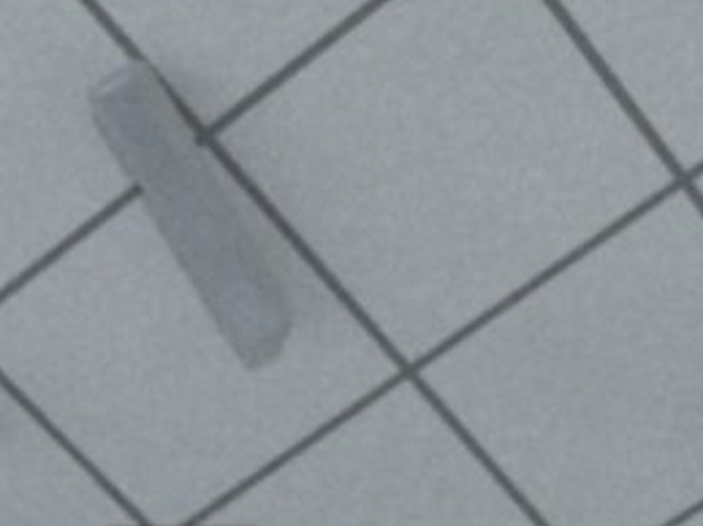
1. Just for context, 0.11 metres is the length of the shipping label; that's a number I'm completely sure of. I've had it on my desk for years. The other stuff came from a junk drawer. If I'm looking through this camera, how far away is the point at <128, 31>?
Somewhere near 0.13 metres.
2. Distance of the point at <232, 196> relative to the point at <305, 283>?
I get 0.015 metres.
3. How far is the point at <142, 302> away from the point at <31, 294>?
It's about 0.014 metres.
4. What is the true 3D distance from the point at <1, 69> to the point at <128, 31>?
They're about 0.016 metres apart.
